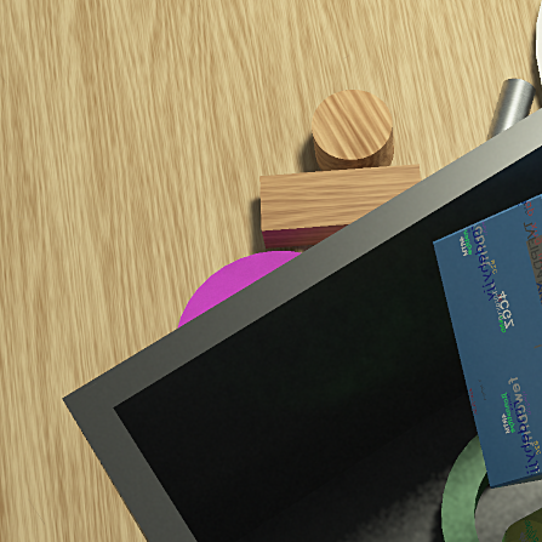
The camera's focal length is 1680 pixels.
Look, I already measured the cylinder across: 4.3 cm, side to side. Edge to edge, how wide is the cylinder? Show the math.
Actual span ≈ 4.3 cm (your figure)
So the width is 4.3 cm.
